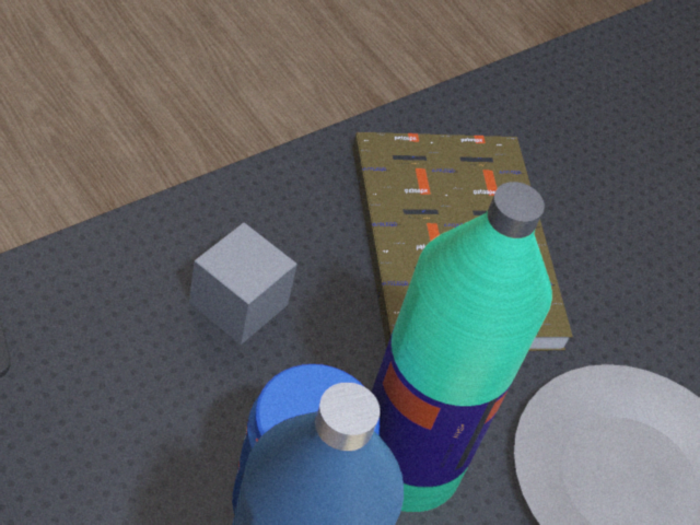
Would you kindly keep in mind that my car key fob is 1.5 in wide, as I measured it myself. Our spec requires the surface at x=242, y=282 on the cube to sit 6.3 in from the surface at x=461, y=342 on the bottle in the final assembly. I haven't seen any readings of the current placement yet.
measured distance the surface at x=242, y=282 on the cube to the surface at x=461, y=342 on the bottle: 10.1 in
